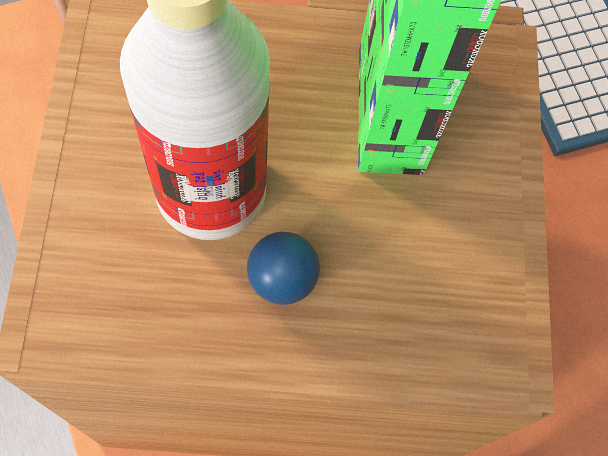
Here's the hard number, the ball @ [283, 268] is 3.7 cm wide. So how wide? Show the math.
Real span = 3.7 cm, as given
So the width is 3.7 cm.
